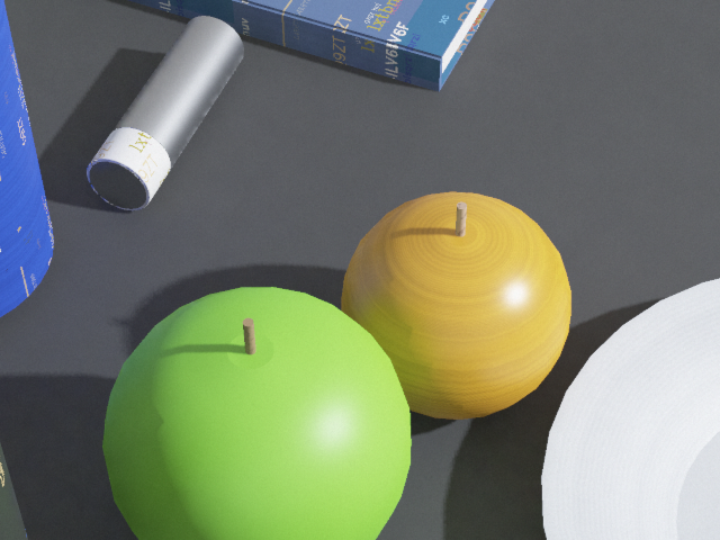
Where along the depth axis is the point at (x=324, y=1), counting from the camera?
Somewhere near 54.4 cm.
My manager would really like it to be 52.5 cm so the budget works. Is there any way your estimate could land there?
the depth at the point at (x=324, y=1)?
Somewhere near 54.4 cm.
